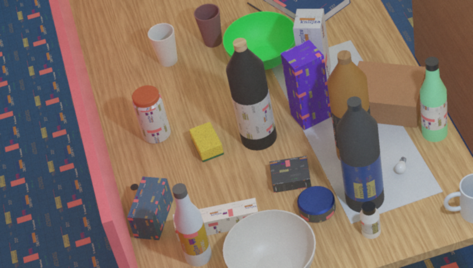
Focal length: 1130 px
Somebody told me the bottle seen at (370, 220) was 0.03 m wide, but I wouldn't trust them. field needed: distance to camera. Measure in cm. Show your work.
Real size ~ 4.2 cm
Endpoints: (360, 221), (379, 218)
Size in pixels = sqrt((379 - 360)**2 + (221 - 218)**2) = 19 px
Depth = focal length * real size / size in pixels = 1130 * 4.2 / 19 = 249.8 cm
